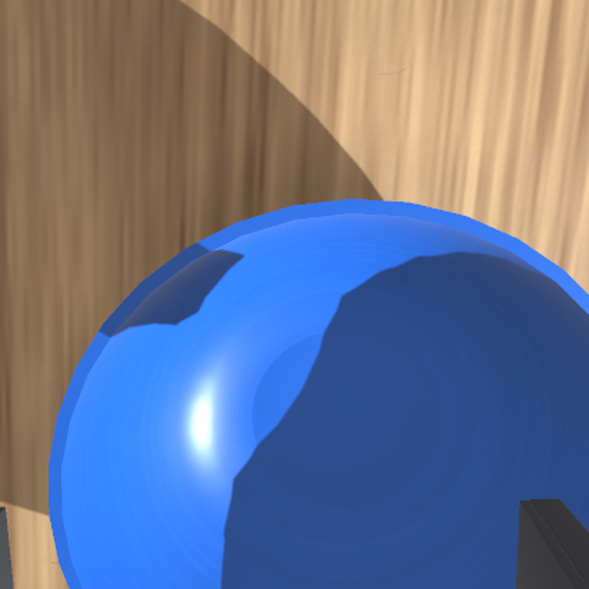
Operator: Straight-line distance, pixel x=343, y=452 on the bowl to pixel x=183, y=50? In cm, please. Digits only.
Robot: 12.8
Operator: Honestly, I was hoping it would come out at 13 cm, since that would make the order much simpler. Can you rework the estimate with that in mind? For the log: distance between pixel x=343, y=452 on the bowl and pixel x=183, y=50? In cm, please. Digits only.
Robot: 12.8
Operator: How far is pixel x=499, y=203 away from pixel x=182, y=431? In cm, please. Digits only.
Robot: 11.4
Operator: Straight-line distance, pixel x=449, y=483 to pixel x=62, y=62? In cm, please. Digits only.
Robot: 16.9
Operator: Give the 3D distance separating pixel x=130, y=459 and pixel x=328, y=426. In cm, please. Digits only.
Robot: 6
